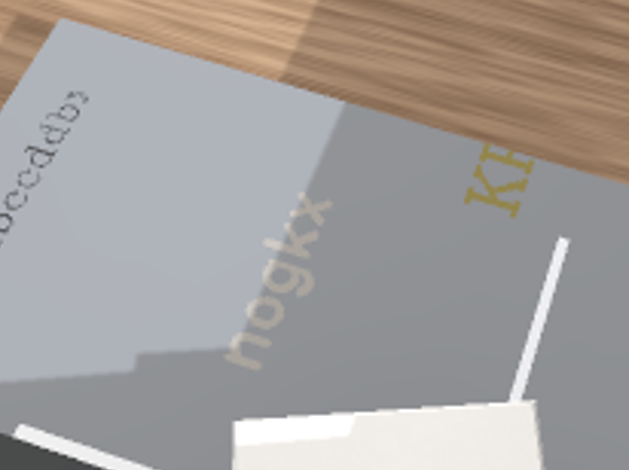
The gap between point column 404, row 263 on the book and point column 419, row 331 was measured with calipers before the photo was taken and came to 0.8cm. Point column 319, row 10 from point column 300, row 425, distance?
Between point column 319, row 10 and point column 300, row 425, the distance is 7.5cm.
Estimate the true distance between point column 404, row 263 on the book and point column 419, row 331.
The direct distance between point column 404, row 263 on the book and point column 419, row 331 works out to 0.8cm.
